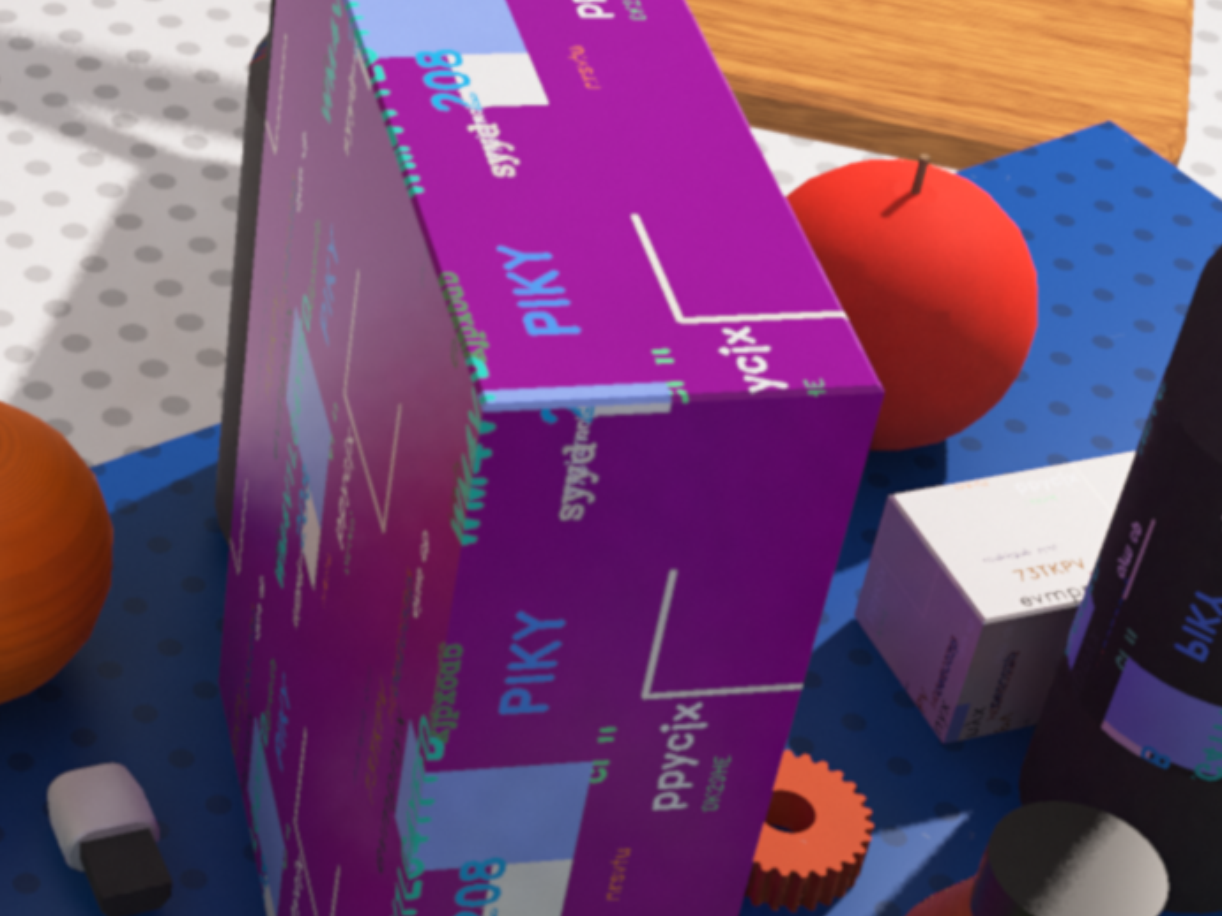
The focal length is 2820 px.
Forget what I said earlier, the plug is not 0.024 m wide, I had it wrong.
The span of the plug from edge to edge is 0.02 m.
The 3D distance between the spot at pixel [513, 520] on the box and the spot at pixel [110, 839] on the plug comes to 0.21 m.
